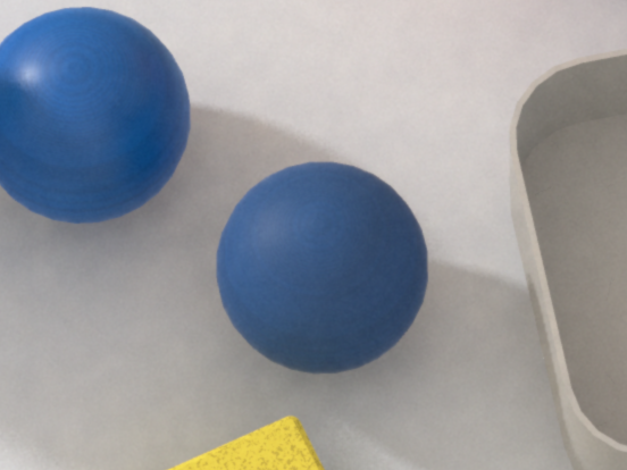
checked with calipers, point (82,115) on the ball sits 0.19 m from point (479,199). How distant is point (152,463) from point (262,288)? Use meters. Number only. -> 0.1
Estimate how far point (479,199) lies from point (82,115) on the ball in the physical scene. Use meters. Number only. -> 0.19
